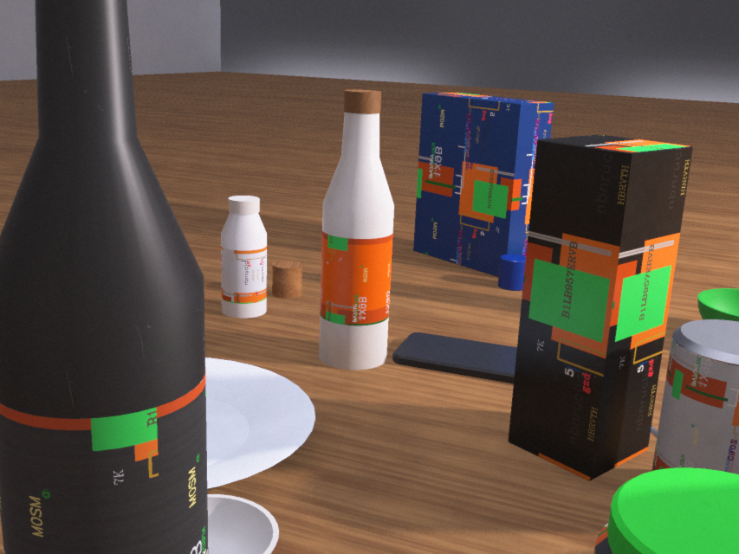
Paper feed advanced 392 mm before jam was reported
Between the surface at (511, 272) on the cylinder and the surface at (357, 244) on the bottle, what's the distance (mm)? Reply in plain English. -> My estimate is 321 mm.
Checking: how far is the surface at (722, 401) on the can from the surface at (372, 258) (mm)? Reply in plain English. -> I get 301 mm.
